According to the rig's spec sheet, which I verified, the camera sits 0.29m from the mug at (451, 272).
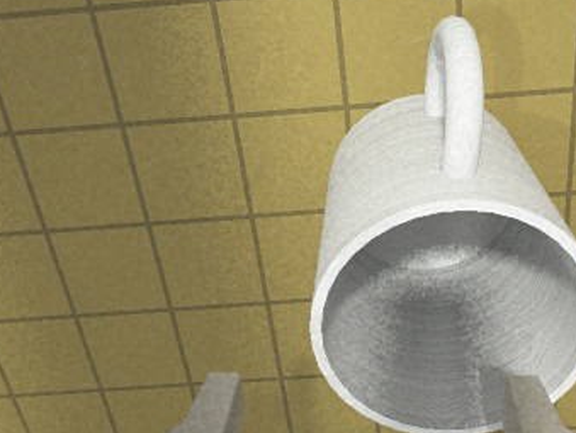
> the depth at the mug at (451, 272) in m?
0.29 m.
